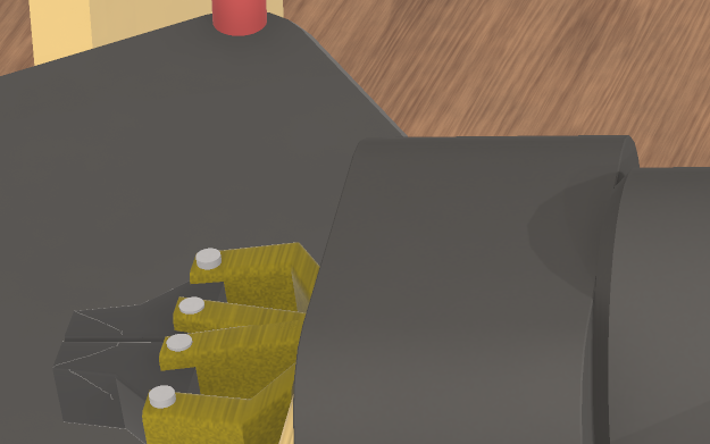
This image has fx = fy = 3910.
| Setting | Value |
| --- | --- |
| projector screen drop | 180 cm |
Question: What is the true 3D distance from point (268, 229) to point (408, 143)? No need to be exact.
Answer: approximately 117 cm

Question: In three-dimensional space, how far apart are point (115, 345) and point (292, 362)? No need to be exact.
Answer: approximately 3 cm

